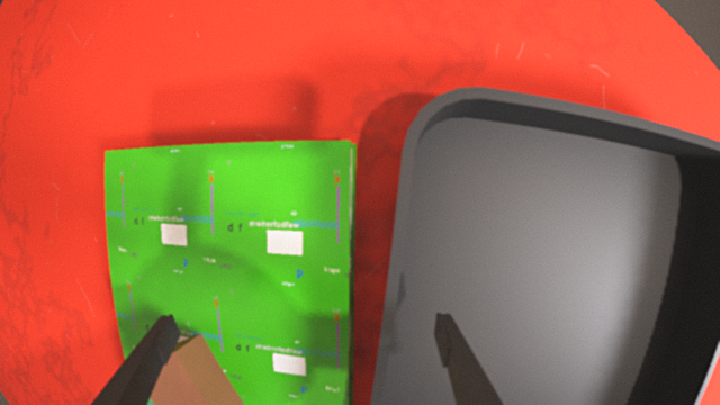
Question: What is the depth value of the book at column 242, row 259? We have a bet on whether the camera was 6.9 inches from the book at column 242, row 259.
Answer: 5.5 inches.

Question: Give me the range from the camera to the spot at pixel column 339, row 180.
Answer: 5.1 inches.

